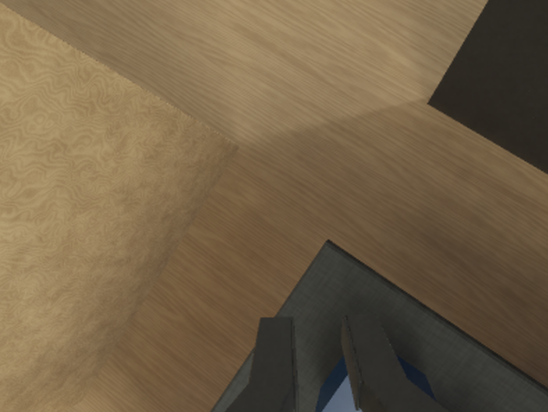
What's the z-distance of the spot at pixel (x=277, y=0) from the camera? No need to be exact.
0.94 meters

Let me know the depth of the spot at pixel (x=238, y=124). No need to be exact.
0.96 meters

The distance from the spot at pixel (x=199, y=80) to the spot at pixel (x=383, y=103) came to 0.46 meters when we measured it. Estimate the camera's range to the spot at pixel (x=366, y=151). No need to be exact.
0.89 meters

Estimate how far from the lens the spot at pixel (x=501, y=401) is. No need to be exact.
0.23 meters

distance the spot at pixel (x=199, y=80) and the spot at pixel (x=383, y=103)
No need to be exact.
0.46 meters

